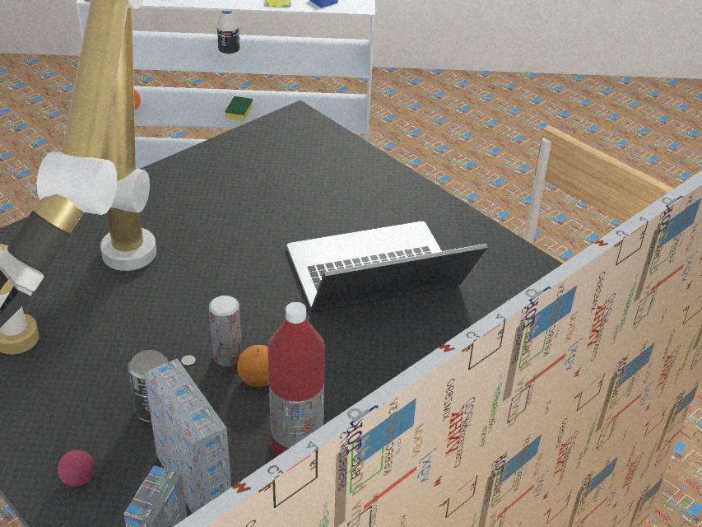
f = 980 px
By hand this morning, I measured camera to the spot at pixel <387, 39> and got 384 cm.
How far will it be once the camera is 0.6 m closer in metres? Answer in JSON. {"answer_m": 3.24}
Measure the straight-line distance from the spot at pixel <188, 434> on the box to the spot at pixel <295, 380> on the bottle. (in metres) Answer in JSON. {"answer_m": 0.16}
